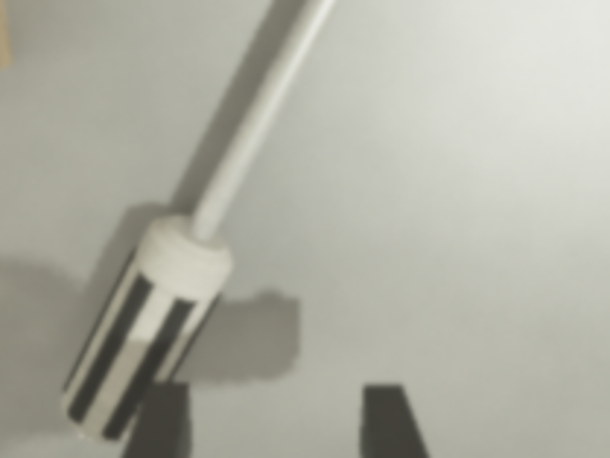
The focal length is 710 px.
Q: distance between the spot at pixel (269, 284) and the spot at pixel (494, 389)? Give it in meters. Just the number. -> 0.059
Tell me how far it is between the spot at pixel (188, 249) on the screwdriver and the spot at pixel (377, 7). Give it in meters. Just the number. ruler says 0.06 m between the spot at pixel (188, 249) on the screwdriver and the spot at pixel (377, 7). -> 0.06
